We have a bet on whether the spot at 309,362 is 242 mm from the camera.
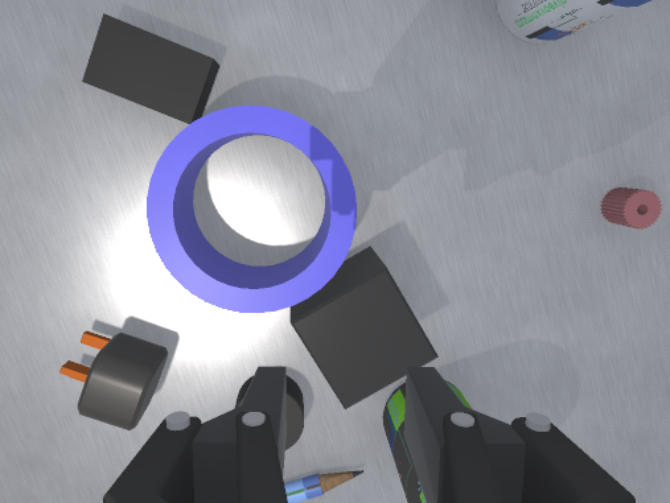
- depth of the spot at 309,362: 307 mm
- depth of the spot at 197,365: 301 mm
